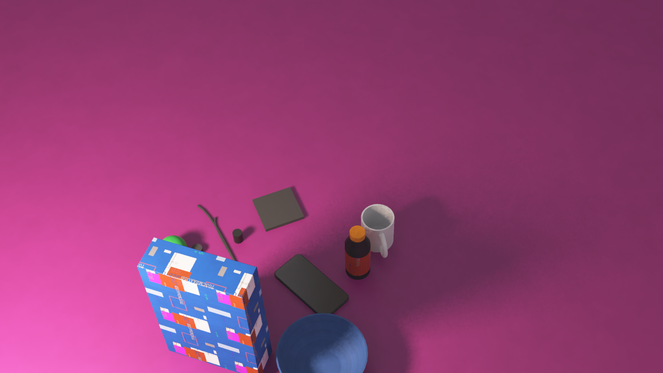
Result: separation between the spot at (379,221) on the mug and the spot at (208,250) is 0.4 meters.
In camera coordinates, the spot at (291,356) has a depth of 1.8 meters.
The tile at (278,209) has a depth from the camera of 2 meters.
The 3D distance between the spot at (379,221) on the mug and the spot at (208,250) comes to 0.4 meters.
